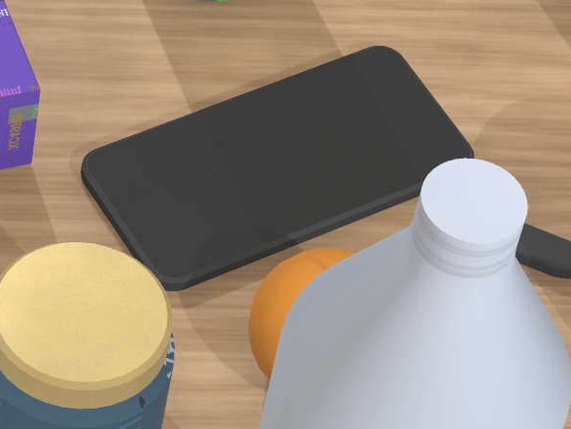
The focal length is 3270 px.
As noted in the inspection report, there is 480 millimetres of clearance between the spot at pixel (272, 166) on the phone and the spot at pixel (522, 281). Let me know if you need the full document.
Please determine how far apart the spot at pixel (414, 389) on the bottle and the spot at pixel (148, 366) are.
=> approx. 265 millimetres
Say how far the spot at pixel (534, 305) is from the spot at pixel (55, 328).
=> approx. 299 millimetres
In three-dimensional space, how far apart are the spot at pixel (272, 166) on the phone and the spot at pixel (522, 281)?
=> 480 millimetres
